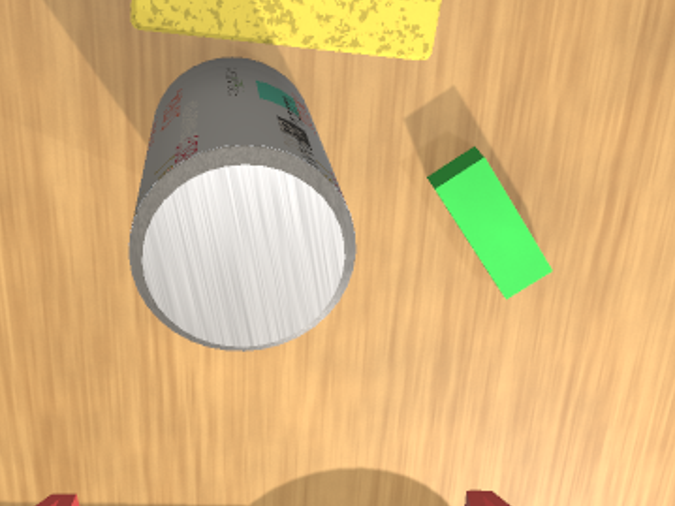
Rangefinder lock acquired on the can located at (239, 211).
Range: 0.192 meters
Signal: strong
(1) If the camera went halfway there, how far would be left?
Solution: 0.096 meters.
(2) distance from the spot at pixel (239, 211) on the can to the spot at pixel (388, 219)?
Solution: ~0.125 meters.
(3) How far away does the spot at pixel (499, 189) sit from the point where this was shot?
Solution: ~0.297 meters.
